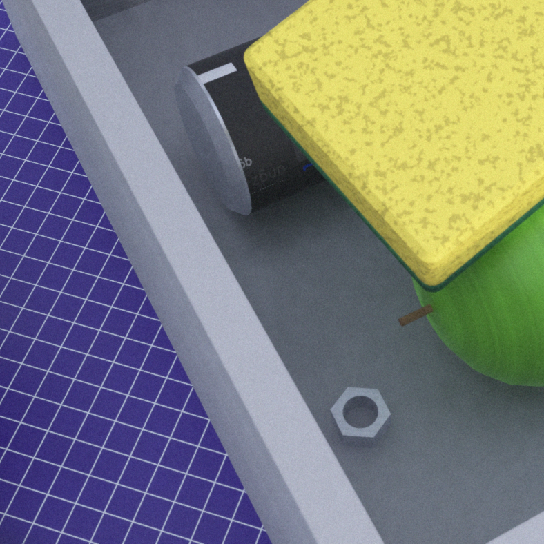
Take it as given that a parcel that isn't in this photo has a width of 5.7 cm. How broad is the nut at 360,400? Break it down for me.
Depth ≈ 32.3 cm
Endpoints: (331, 415), (390, 419)
Span in pixels = √((390 - 331)² + (419 - 415)²) = 59 px
Focal length ≈ 1060 px
Real span = depth × span in pixels / focal length = 32.3 × 59 / 1060 = 1.8 cm
